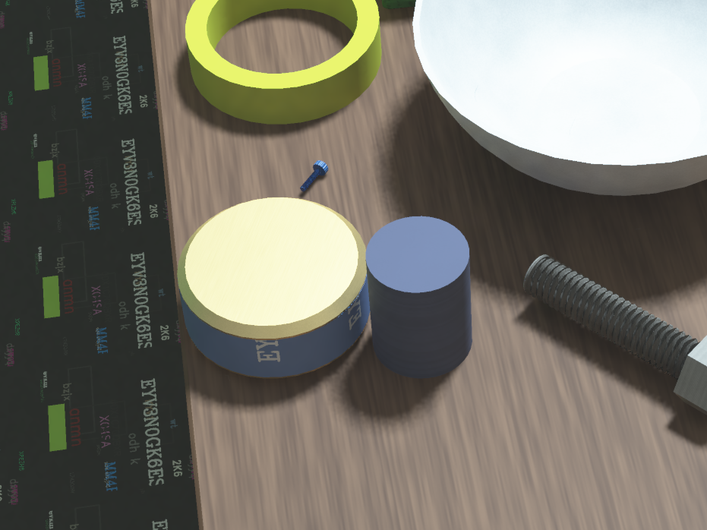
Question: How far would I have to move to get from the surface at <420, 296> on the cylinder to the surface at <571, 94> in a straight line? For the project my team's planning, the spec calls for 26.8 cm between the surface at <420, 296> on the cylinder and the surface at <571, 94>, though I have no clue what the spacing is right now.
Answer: Roughly 19.5 cm

